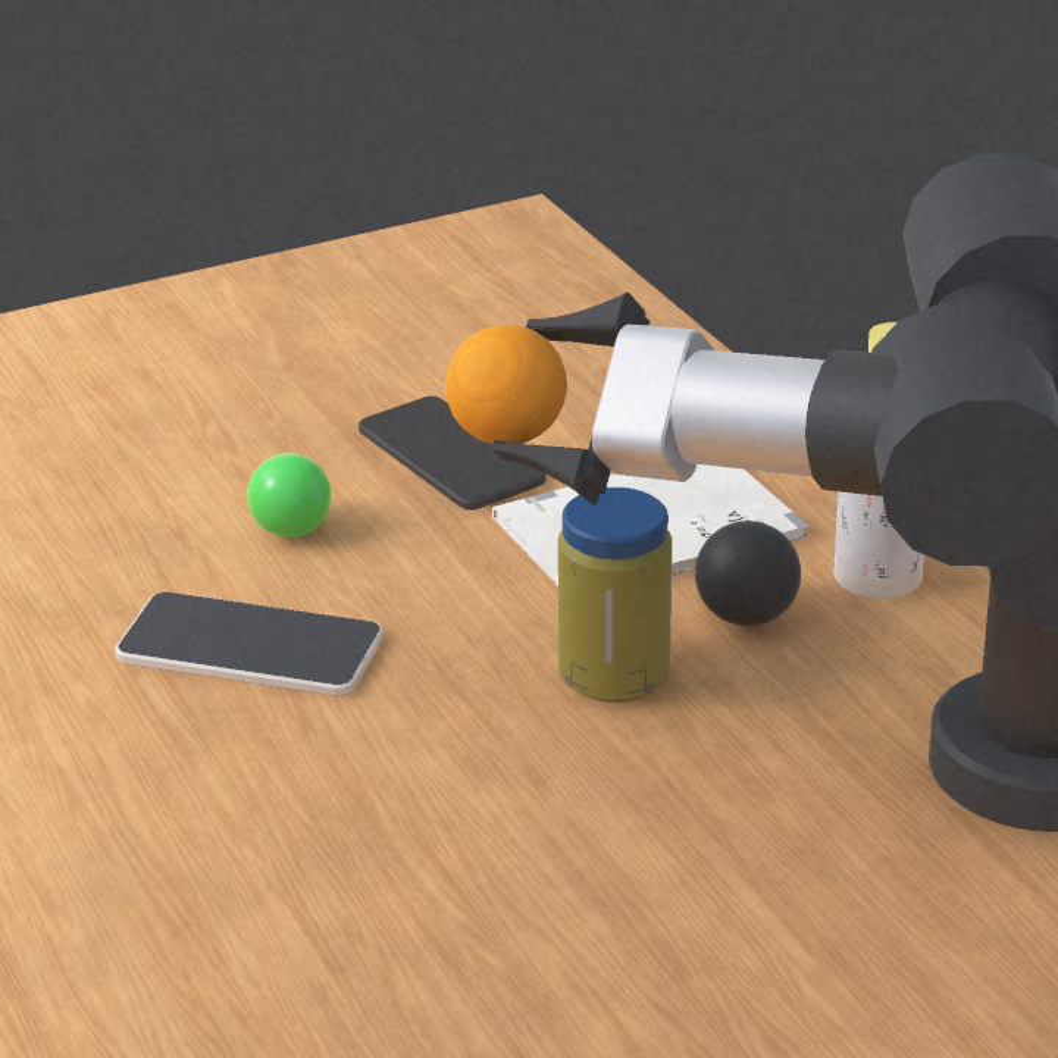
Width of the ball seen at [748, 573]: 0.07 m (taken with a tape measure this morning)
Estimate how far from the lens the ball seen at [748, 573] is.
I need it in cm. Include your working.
Actual size ~ 7.0 cm (given)
Endpoints: (695, 573), (800, 573)
Size in pixels = 800 - 695 = 105 px
Focal length ~ 2740 px
Depth = focal length * actual size / size in pixels = 2740 * 7.0 / 105 = 182.7 cm
